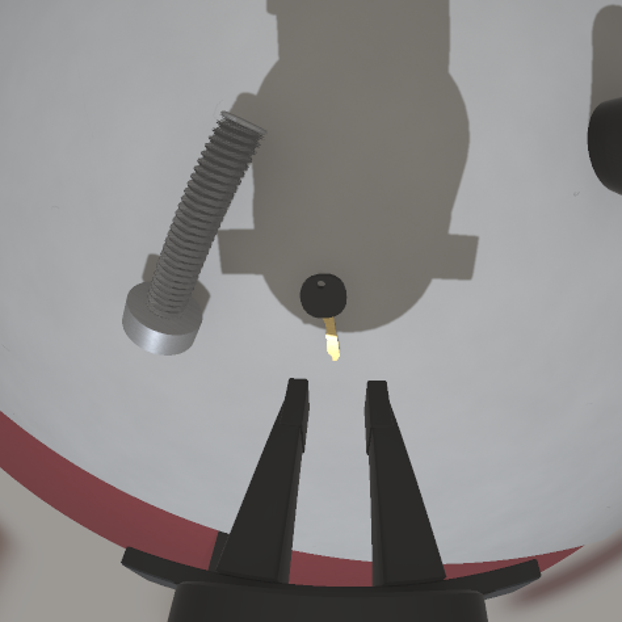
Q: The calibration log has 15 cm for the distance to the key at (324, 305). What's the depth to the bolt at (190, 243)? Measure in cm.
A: 11.9 cm.
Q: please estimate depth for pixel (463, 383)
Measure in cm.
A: 16.9 cm.
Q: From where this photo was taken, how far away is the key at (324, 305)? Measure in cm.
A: 15 cm.
